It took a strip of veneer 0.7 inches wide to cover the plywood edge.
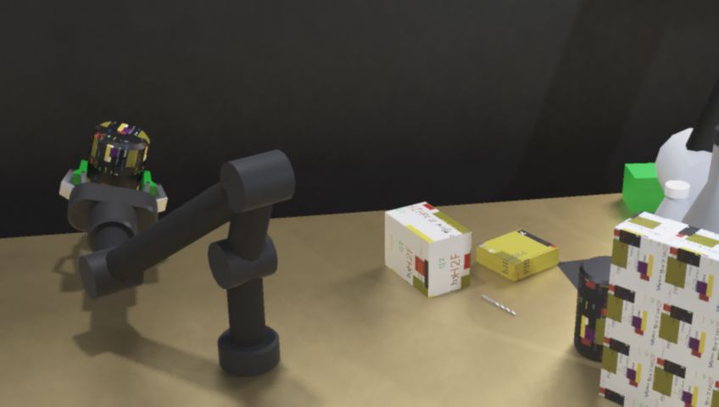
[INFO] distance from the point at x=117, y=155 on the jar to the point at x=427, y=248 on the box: 18 inches
